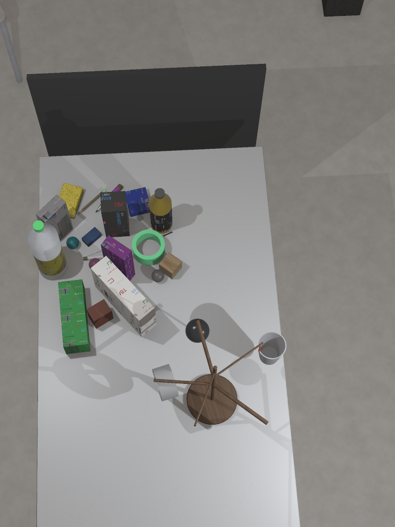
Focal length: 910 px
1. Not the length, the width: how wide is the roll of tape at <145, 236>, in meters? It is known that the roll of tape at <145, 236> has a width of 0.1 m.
0.1 m.
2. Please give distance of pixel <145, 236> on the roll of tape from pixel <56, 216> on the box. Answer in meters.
0.29 m.
